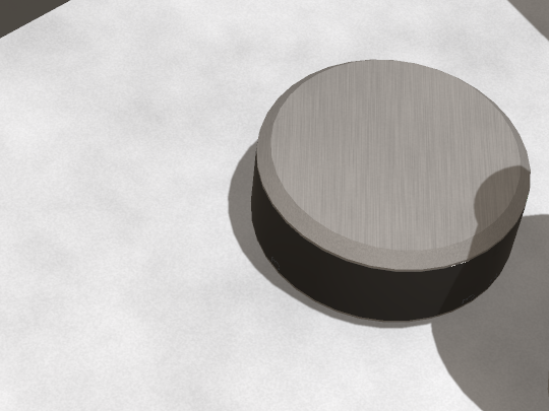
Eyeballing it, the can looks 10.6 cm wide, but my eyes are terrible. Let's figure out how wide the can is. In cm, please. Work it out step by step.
Depth ≈ 46.7 cm
Edge pixels: (255, 172), (523, 210)
Size in pixels = √((523 − 255)² + (210 − 172)²) = 271 px
Focal length ≈ 1550 px
Real size = depth × size in pixels ÷ focal length = 46.7 × 271 ÷ 1550 = 8.2 cm
